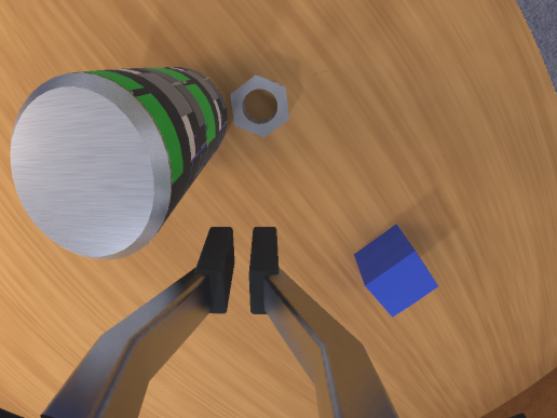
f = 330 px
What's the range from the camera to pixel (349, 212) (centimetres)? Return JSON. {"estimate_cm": 23}
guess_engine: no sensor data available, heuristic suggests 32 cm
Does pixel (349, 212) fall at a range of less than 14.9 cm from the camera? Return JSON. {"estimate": false}
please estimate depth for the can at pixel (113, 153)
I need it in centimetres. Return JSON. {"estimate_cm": 8.9}
